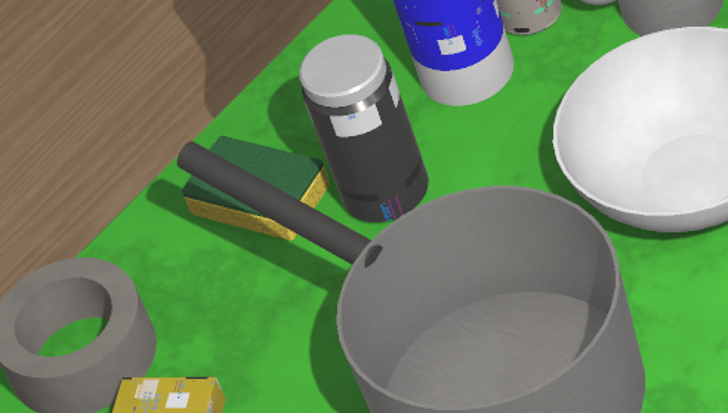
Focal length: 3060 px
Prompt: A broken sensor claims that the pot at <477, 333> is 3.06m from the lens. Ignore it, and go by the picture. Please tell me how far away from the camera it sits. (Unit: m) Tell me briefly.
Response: Measured from the camera, the pot at <477, 333> is 2.23m away.

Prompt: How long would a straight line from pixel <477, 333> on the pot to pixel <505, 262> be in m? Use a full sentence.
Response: Measured in 3D, the distance from pixel <477, 333> on the pot to pixel <505, 262> is 0.06m.

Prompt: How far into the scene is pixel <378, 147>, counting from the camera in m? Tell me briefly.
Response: The scene depth at pixel <378, 147> is 2.27m.

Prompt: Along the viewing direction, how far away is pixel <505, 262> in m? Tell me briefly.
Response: Along the camera's viewing axis, pixel <505, 262> is 2.23m out.

